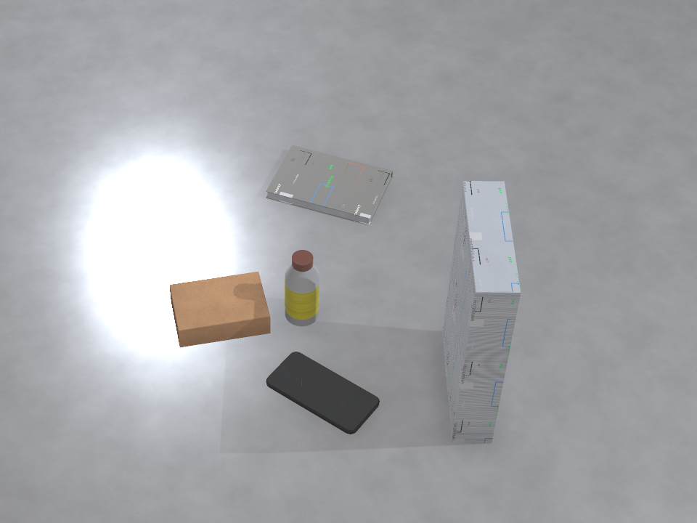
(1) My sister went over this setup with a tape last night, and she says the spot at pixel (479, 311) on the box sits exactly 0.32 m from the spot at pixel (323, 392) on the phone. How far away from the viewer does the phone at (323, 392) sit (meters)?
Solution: 1.75 meters
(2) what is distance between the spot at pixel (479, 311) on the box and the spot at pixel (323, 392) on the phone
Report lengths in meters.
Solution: 0.32 meters
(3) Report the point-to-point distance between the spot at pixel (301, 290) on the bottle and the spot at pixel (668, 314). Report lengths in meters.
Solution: 0.54 meters
